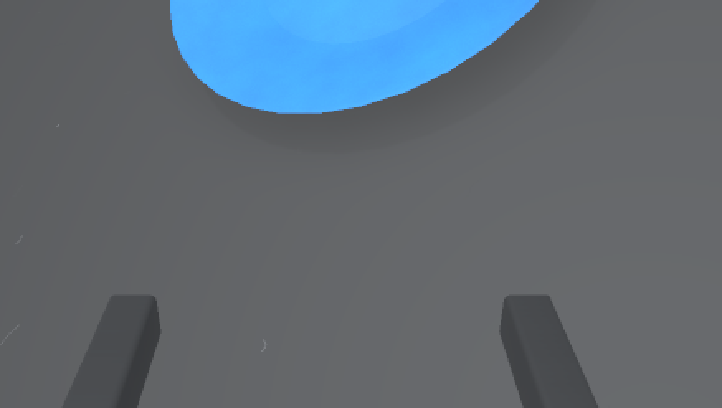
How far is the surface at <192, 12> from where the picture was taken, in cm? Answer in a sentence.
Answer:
The surface at <192, 12> sits about 37.9 centimetres away.
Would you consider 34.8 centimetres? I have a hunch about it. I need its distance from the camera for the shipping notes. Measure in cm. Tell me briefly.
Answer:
Approximately 37.9 centimetres.
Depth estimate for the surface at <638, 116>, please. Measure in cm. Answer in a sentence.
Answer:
It's about 27.3 centimetres away.
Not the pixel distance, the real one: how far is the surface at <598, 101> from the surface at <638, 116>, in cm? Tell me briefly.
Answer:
Around 1.6 centimetres, point to point.
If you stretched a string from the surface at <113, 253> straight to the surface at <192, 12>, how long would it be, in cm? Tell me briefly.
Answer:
13.4 centimetres or so.
